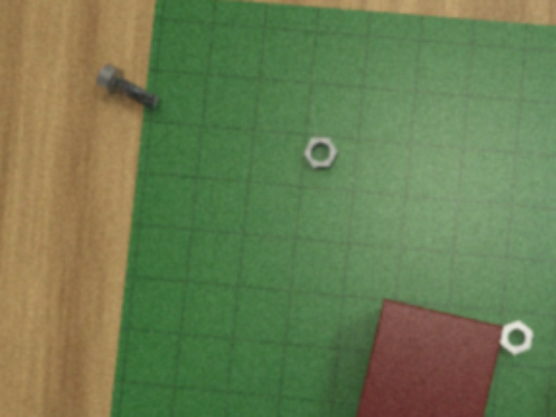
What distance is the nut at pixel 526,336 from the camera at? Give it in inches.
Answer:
roughly 9.1 inches
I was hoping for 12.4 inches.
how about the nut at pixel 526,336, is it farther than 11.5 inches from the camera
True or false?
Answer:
false
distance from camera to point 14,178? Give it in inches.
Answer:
roughly 11 inches
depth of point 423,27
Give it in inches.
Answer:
roughly 10.3 inches
